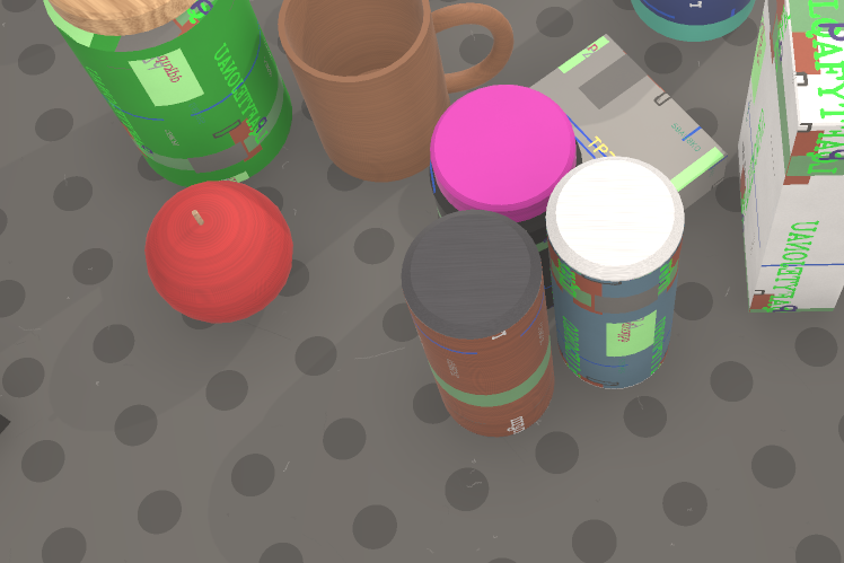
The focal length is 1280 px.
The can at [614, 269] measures 5 cm across.
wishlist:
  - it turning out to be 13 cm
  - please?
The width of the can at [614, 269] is 5 cm.
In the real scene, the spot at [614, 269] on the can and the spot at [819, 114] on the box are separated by 9 cm, point to point.
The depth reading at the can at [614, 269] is 47 cm.
